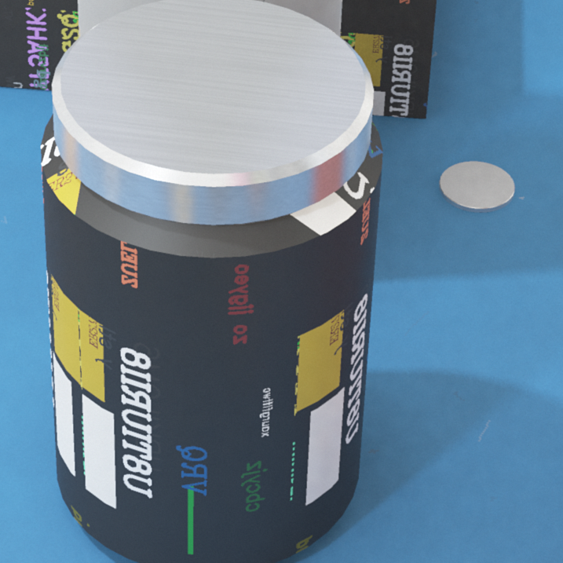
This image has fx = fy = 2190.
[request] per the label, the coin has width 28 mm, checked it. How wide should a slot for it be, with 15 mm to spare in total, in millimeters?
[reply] 43
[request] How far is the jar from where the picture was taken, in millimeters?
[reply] 574
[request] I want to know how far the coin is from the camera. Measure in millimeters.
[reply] 808
